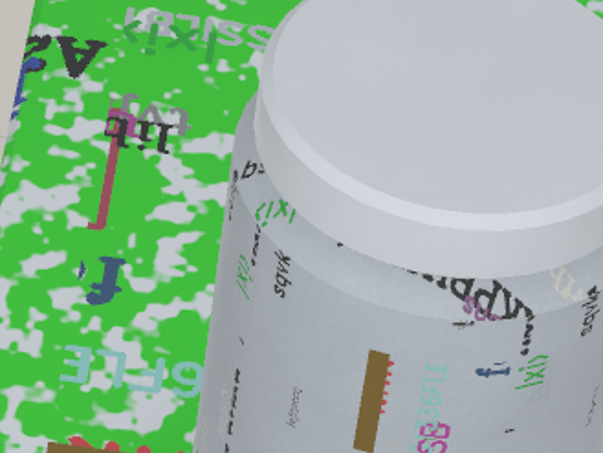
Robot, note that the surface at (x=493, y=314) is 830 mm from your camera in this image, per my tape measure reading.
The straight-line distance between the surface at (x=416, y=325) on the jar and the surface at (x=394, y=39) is 59 mm.
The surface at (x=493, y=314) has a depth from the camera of 830 mm.
